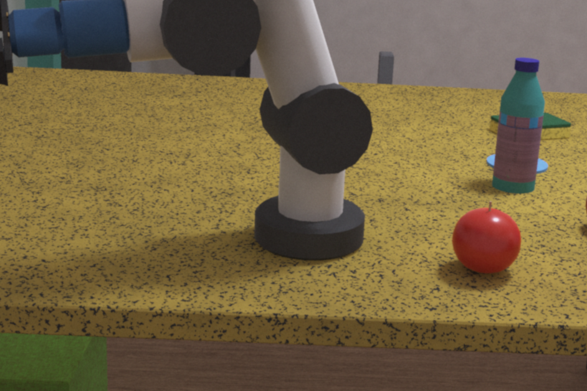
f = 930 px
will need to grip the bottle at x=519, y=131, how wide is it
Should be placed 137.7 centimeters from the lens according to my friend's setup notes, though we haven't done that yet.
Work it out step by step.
Distance from the camera ≈ 118.6 cm
Edge pixels: (498, 123), (541, 128)
Size in pixels = √((541 - 498)² + (128 - 123)²) = 43 px
Real size = distance from the camera × size in pixels / focal length = 118.6 × 43 / 930 = 5.5 cm
